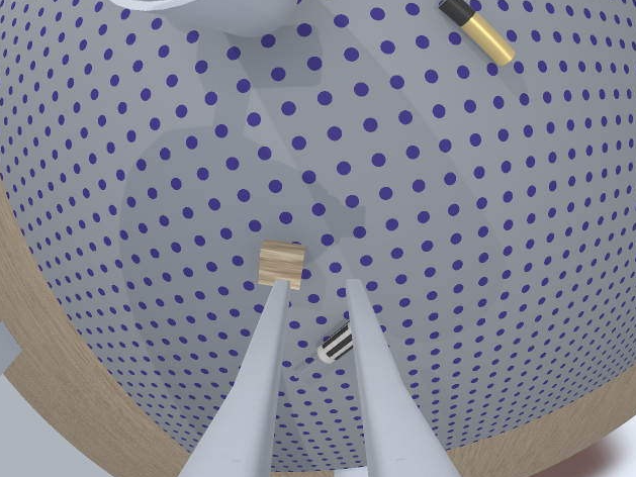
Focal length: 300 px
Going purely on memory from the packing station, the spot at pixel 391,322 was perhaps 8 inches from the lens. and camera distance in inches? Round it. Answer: 9 inches
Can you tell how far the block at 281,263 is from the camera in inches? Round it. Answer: 7 inches
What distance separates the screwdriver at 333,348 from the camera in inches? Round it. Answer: 8 inches
